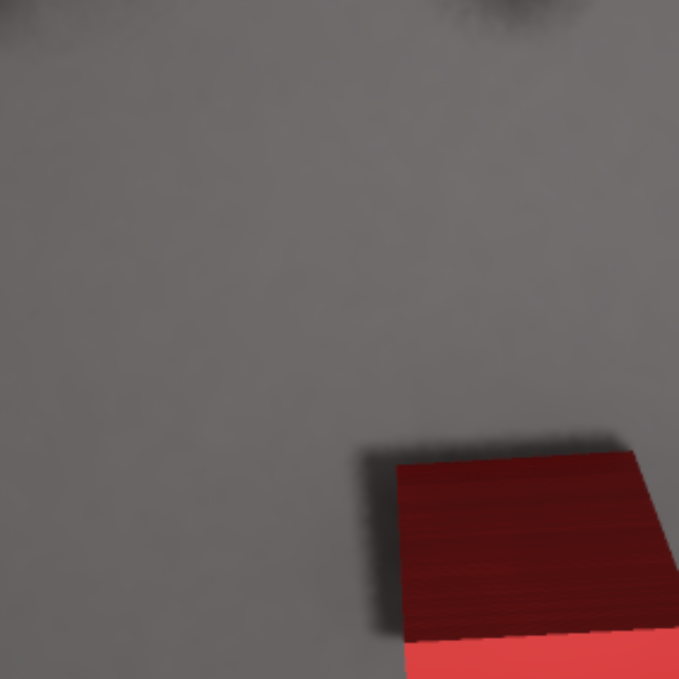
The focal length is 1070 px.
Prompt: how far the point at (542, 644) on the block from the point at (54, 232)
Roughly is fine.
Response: Somewhere around 12cm.

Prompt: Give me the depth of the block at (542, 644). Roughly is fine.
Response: Approximately 19cm.

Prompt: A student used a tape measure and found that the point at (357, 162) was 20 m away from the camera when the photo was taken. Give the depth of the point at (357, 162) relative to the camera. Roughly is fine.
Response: Roughly 20cm. The 20 m figure must have the wrong number or unit.

